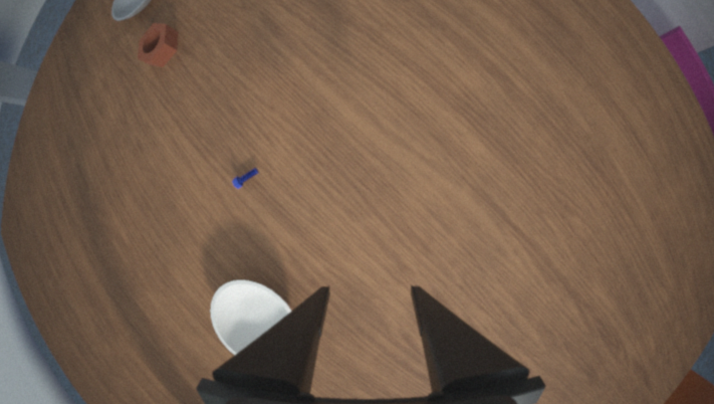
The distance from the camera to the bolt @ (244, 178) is 21cm.
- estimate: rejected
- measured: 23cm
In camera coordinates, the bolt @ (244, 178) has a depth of 23cm.
